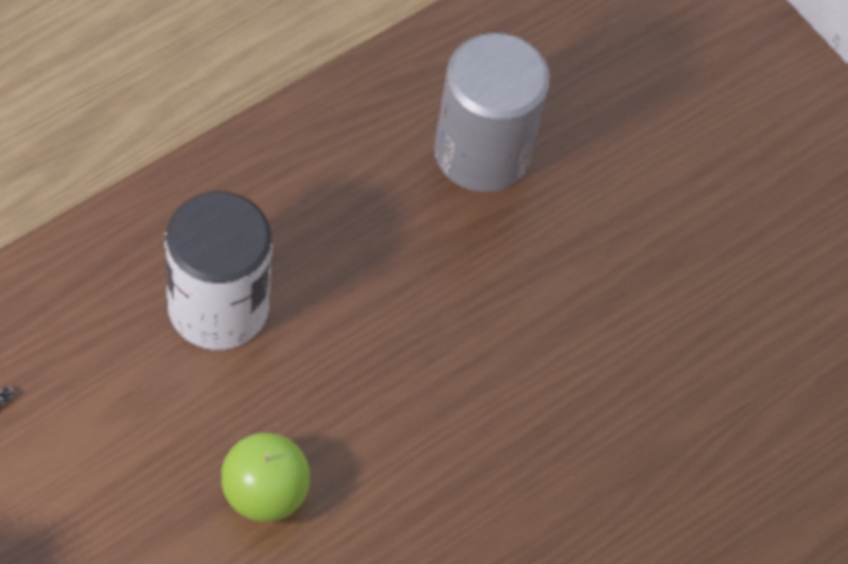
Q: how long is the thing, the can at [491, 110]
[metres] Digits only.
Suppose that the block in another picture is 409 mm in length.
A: 0.12
